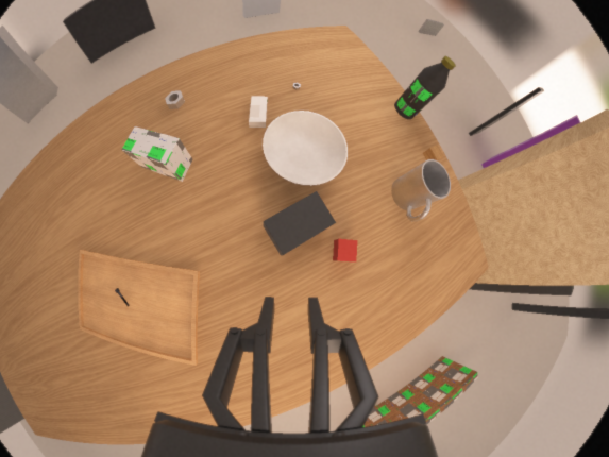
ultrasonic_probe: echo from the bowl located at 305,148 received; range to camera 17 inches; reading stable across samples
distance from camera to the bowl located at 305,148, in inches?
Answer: 17
